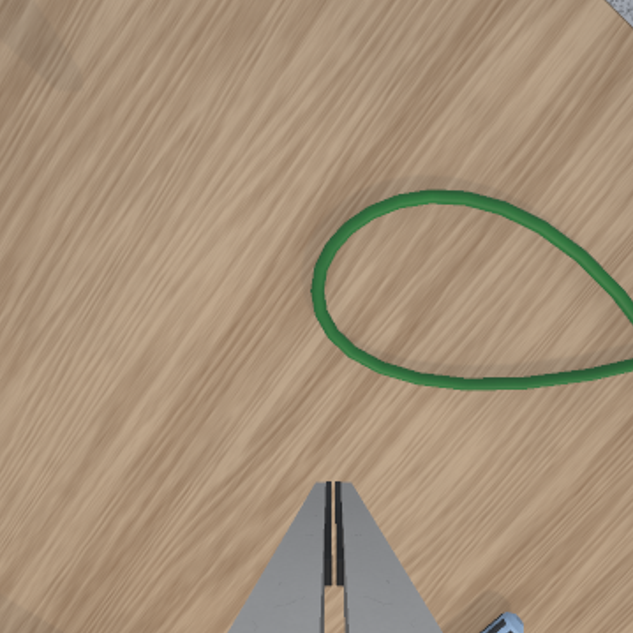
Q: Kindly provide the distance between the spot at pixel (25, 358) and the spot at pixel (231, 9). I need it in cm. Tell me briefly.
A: Roughly 16.2 centimetres.
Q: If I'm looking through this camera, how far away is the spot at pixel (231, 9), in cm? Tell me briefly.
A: Roughly 17.5 centimetres.
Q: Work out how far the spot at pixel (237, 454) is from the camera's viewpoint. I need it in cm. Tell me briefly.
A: I'd estimate 21.2 centimetres.
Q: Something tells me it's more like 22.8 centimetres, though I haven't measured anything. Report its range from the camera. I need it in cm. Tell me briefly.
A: Its depth is about 21.2 centimetres.
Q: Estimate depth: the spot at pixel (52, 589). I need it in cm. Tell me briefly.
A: The camera is 22.7 centimetres from the spot at pixel (52, 589).
